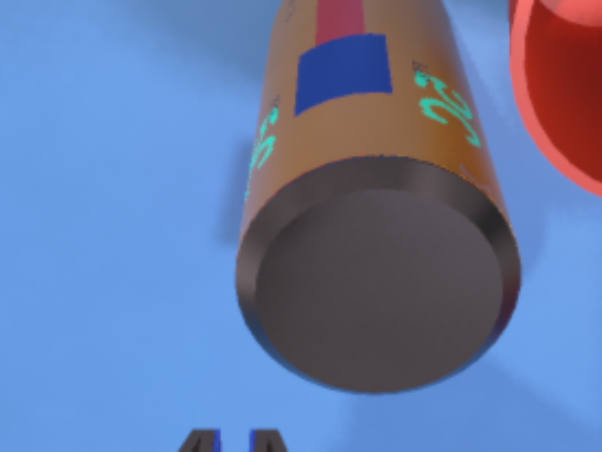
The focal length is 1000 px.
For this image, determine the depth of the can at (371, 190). 17 cm
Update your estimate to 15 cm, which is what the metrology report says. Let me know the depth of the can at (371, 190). 15 cm
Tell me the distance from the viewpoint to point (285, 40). 21.8 cm
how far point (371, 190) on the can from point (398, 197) 0.4 cm
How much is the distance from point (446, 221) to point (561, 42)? 10.6 cm
